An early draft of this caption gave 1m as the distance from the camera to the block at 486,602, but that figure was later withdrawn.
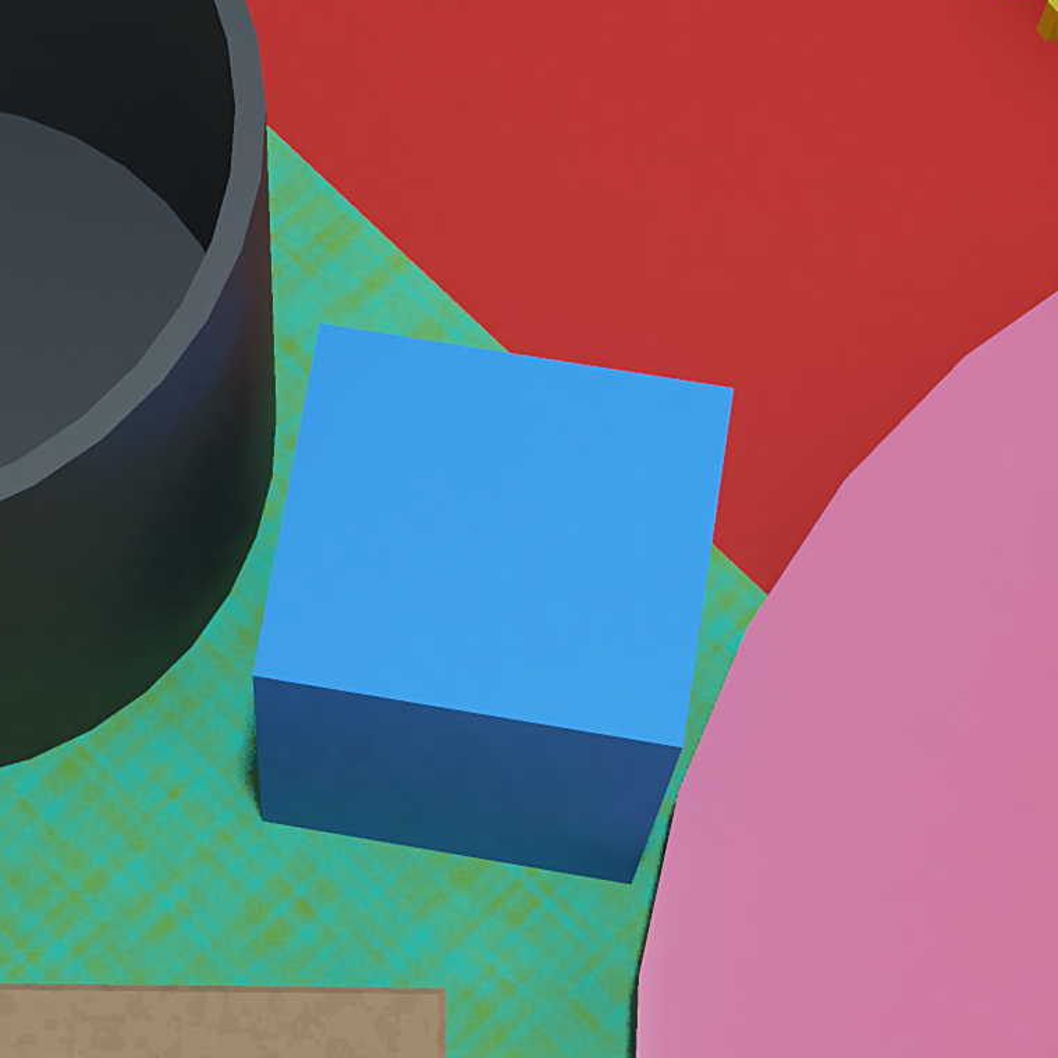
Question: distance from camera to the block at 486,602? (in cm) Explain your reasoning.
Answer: Real size ≈ 4.3 cm
Edge pixels: (273, 571), (698, 638)
Size in the image = √((698 − 273)² + (638 − 571)²) = 430 px
Focal length ≈ 3150 px
Distance from the camera = focal length × real size / size in the image = 3150 × 4.3 / 430 = 31.5 cm
